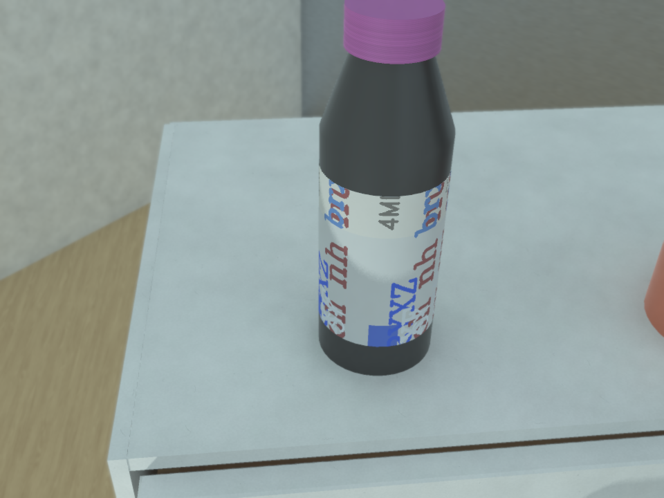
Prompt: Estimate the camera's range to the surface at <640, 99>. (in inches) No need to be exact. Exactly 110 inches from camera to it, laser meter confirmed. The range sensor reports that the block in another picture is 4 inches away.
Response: 110 inches

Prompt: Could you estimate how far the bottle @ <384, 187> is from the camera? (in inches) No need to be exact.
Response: 9 inches

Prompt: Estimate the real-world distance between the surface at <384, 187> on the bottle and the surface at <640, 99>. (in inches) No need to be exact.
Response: 112 inches

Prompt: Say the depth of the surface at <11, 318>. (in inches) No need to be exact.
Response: 107 inches

